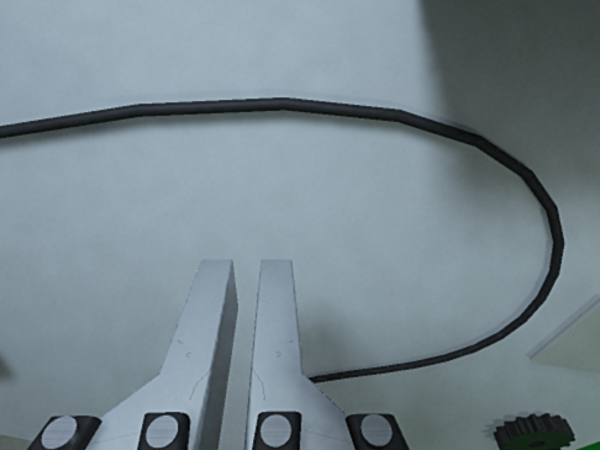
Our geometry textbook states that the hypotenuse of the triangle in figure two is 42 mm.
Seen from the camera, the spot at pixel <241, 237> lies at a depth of 137 mm.
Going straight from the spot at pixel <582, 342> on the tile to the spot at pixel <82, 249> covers 228 mm.
